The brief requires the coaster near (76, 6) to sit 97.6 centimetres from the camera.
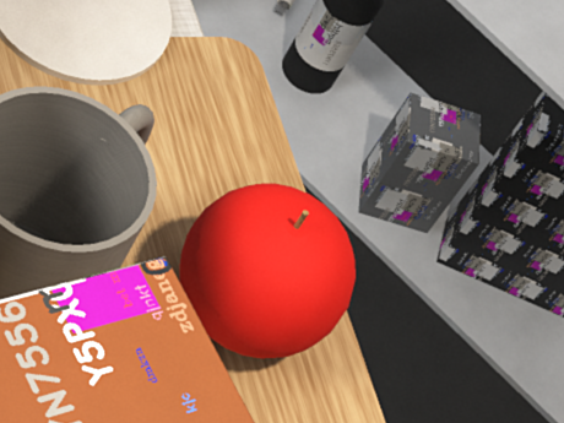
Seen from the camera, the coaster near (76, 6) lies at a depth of 95.2 centimetres.
